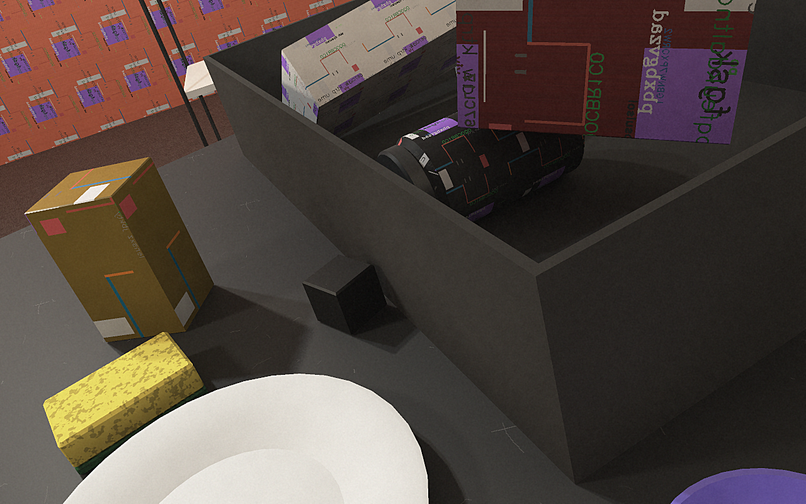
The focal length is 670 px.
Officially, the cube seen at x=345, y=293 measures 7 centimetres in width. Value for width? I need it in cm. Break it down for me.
Actual span = 7.0 cm (given)
So the width is 7.0 cm.
